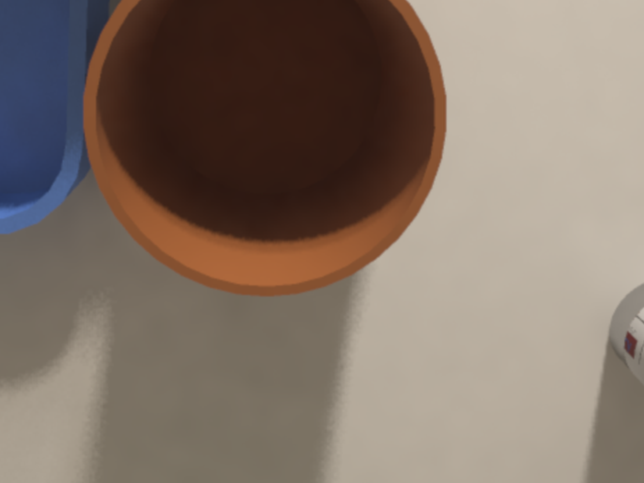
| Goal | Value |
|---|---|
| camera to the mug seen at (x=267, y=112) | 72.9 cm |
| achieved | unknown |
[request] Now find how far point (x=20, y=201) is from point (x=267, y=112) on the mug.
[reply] The distance from point (x=267, y=112) on the mug to point (x=20, y=201) is 9.7 cm.
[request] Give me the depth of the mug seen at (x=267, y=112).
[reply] The z-distance from the camera to the mug seen at (x=267, y=112) is 29.9 cm.
